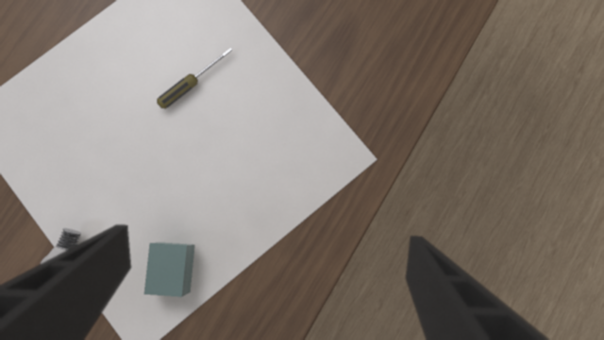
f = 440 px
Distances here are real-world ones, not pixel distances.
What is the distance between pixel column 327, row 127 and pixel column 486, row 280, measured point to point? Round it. 37in
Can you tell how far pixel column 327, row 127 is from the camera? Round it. 17in
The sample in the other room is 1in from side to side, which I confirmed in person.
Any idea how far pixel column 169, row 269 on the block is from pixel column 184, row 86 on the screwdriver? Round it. 7in
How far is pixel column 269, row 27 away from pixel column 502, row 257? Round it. 40in
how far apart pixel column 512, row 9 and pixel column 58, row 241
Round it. 52in
